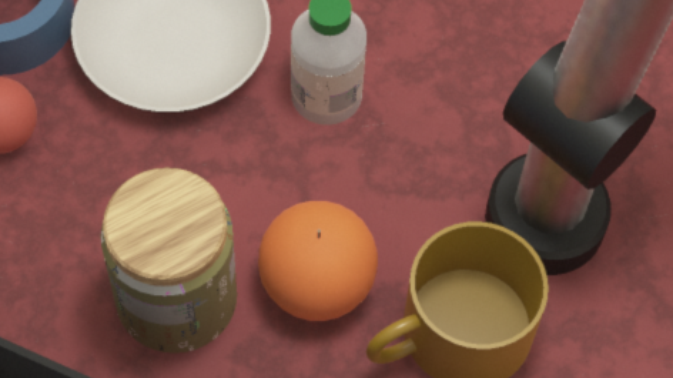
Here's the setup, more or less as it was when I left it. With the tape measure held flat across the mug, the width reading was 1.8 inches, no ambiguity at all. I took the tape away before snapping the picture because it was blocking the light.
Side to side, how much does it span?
1.8 inches
